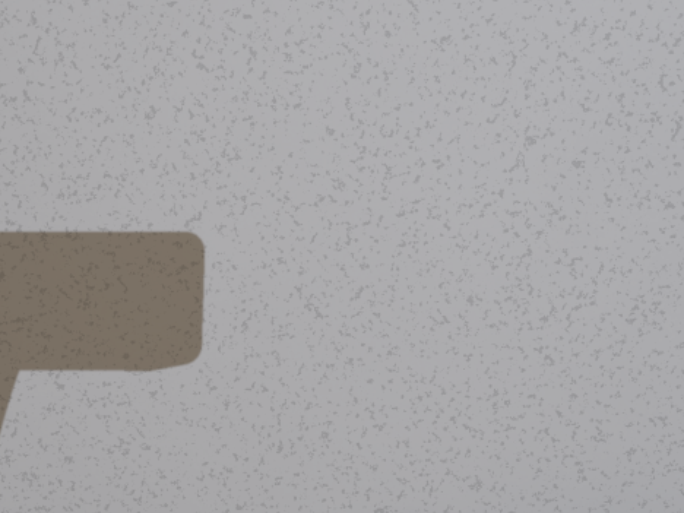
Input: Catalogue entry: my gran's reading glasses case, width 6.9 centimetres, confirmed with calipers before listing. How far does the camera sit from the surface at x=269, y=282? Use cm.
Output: 16.1
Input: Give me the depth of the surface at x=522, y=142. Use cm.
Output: 16
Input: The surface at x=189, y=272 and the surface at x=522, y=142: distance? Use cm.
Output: 7.4
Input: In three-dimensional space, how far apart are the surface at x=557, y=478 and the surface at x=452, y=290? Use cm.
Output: 4.9
